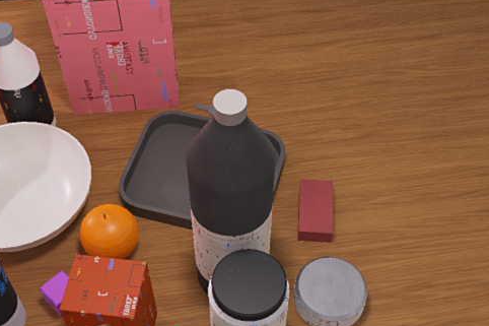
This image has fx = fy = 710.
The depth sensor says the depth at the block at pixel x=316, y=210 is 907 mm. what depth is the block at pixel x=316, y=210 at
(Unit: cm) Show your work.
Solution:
Distance from the camera = 90.7 cm (as stated)
Answer: 90.7 cm
